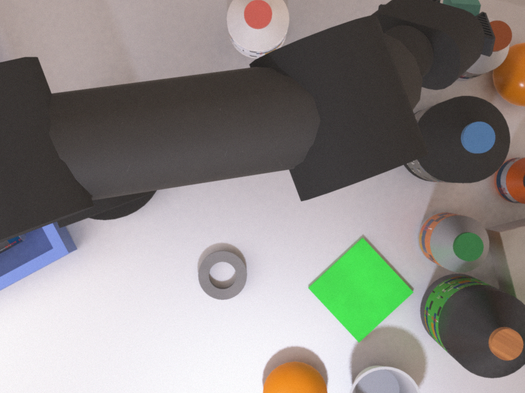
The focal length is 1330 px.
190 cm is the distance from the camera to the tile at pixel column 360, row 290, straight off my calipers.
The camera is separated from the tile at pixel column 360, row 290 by 190 cm.
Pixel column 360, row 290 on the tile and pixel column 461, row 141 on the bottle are 42 cm apart.
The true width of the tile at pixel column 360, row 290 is 11 cm.
